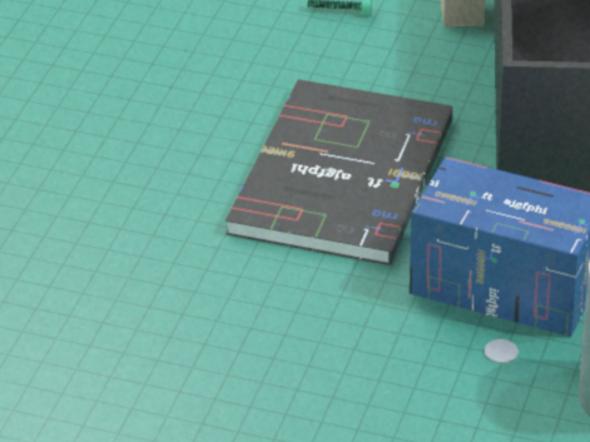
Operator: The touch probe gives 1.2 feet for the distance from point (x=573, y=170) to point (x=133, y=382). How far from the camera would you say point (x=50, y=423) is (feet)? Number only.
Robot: 5.5
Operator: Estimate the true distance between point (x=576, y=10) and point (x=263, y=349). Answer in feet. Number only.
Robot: 1.5
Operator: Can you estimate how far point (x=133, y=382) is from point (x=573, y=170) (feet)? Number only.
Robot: 1.2
